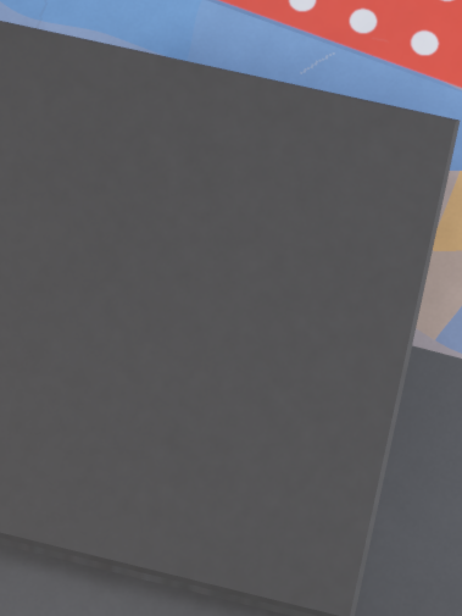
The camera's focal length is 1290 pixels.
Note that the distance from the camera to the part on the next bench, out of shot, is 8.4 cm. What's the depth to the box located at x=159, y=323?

22.9 cm

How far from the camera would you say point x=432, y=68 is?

110.8 cm

